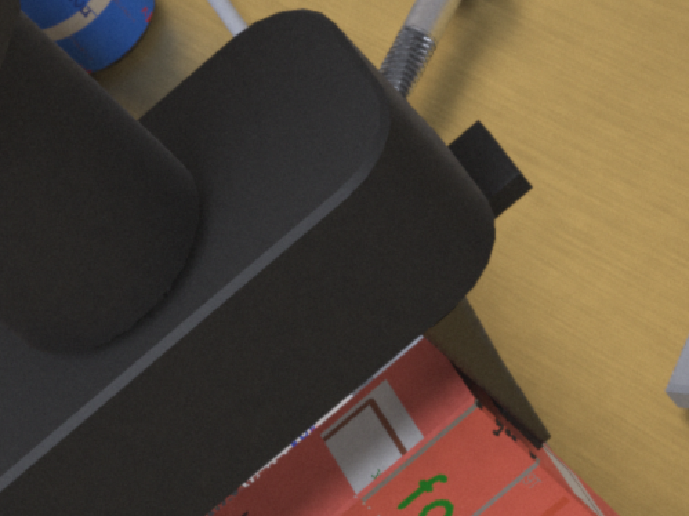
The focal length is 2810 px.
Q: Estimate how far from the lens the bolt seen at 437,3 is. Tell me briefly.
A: I'd say 107.1 cm.
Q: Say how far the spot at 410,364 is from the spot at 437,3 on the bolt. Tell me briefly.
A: About 52.3 cm apart.
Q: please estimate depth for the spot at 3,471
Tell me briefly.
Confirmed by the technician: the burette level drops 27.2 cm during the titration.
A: It's 49.3 cm away.
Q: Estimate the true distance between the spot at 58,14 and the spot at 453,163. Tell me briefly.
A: They're about 67.3 cm apart.
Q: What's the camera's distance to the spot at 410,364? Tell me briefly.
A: Maybe 56.2 cm.
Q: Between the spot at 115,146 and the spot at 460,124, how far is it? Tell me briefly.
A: Close to 58.4 cm.
